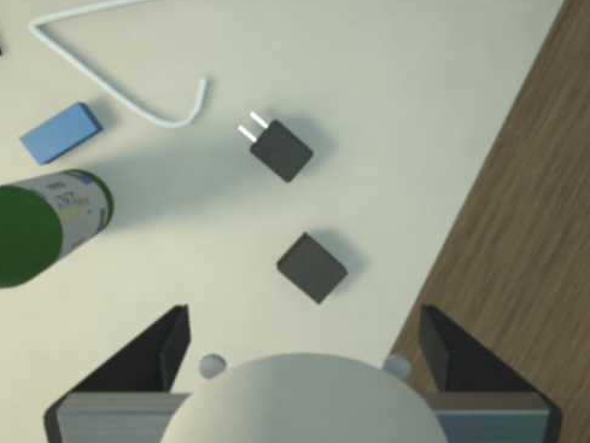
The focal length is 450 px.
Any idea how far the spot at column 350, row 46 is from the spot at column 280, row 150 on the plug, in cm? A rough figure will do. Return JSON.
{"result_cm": 9}
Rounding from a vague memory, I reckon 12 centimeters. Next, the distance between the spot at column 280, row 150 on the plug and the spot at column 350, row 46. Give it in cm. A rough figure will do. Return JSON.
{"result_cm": 9}
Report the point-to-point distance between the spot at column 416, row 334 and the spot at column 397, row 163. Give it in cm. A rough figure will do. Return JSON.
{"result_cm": 83}
